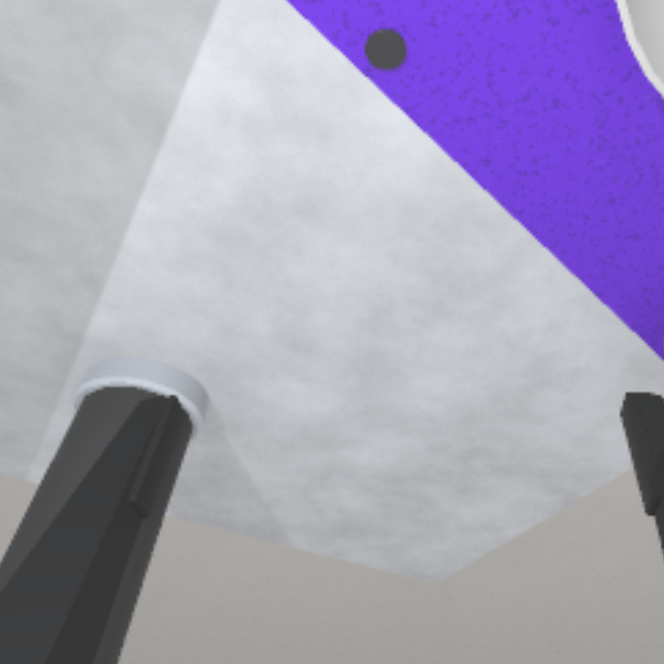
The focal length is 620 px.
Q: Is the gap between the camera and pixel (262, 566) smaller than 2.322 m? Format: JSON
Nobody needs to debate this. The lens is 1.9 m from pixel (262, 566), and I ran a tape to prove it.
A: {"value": true}
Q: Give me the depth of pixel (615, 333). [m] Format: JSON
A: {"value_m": 0.285}
